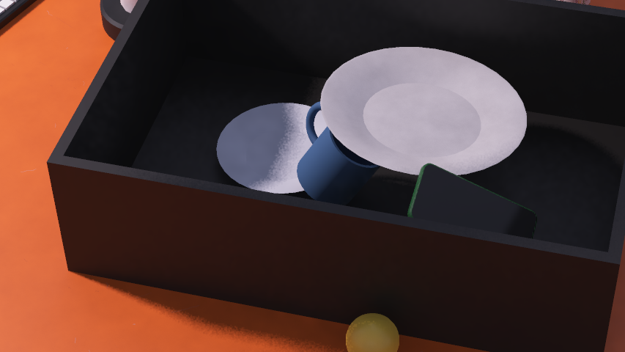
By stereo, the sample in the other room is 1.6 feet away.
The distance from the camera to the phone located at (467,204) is 5 feet.
